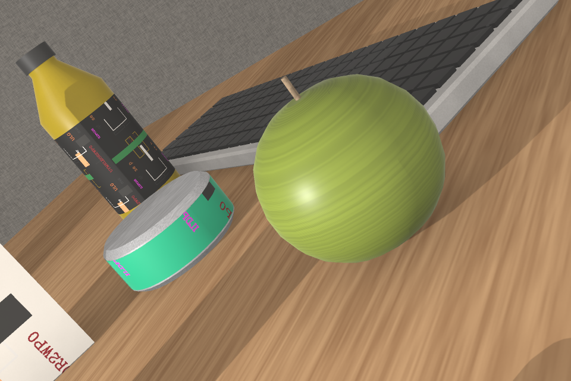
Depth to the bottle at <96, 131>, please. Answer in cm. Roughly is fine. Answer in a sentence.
The bottle at <96, 131> has a depth from the camera of 55 centimeters.

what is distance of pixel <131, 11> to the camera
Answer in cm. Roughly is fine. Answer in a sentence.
Measured from the camera, pixel <131, 11> is 349 centimeters away.

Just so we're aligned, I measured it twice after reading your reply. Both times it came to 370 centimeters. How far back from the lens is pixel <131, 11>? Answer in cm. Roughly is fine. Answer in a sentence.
Measured from the camera, pixel <131, 11> is 370 centimeters away.

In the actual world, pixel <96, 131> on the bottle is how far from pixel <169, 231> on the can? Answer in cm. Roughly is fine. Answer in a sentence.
Pixel <96, 131> on the bottle and pixel <169, 231> on the can are 20 centimeters apart.

